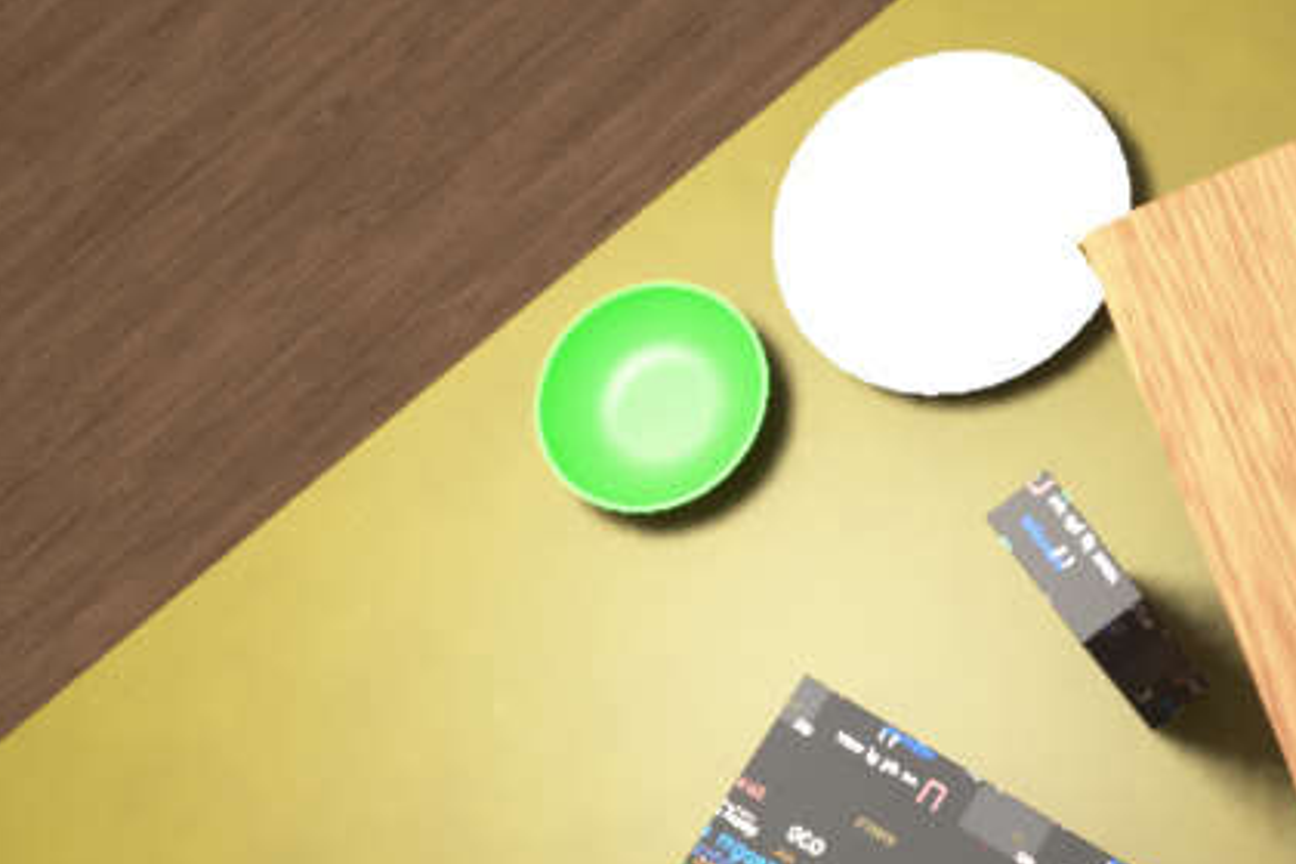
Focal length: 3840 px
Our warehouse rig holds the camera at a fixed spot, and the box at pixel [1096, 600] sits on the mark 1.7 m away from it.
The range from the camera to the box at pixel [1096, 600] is 1.7 m.
